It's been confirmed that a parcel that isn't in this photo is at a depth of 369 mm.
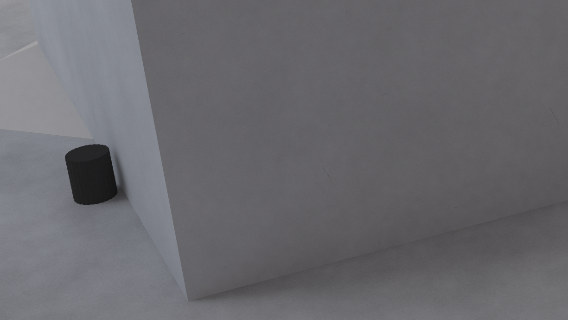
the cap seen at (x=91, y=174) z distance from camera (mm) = 836
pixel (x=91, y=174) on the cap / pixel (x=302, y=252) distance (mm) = 142
